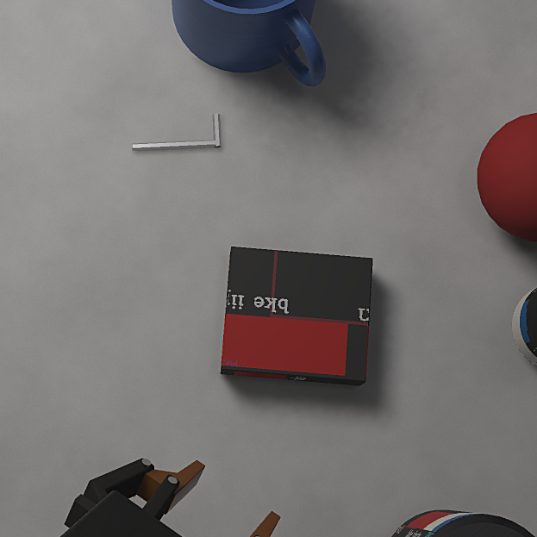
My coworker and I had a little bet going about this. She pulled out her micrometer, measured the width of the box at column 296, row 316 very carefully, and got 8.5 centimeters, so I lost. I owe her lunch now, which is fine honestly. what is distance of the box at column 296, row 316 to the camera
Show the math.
Real span = 8.5 cm (given)
Endpoints: (226, 310), (369, 322)
Span in the image = √((369 − 226)² + (322 − 310)²) = 144 px
Focal length ≈ 1190 px
Distance from the camera = focal length × real span / span in the image = 1190 × 8.5 / 144 = 70.2 cm
